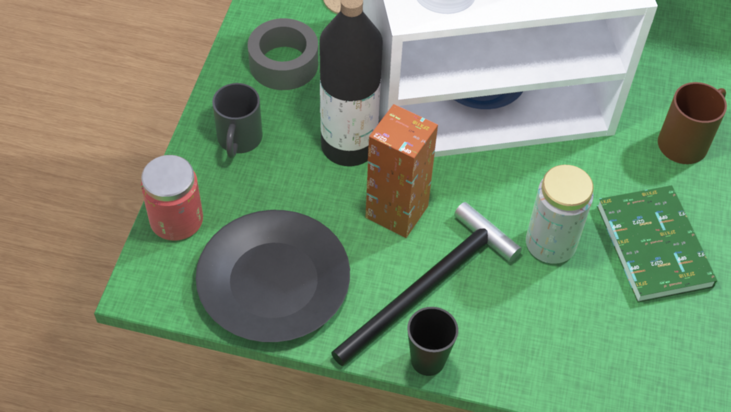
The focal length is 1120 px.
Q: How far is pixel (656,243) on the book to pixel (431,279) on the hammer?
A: 34 cm
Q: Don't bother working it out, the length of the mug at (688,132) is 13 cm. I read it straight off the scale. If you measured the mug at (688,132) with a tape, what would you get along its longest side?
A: 13 cm
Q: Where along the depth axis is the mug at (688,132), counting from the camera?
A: 172 cm
